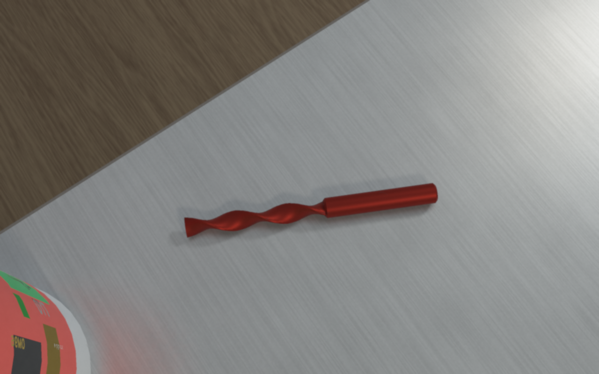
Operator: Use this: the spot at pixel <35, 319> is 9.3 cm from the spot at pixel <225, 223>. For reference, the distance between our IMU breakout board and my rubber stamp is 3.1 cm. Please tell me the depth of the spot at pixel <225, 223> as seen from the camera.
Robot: It's 31.1 cm away.
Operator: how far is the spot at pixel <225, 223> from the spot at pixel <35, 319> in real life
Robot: I get 9.3 cm.
